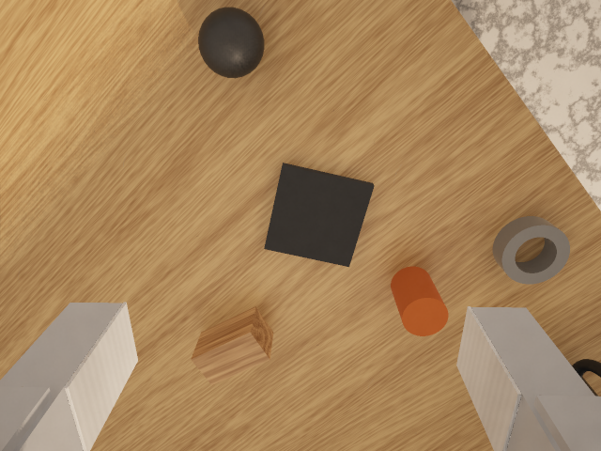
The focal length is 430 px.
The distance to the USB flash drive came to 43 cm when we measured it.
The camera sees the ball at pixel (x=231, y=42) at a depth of 26 cm.
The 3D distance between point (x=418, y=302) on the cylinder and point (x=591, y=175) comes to 105 cm.
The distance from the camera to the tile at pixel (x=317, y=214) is 34 cm.
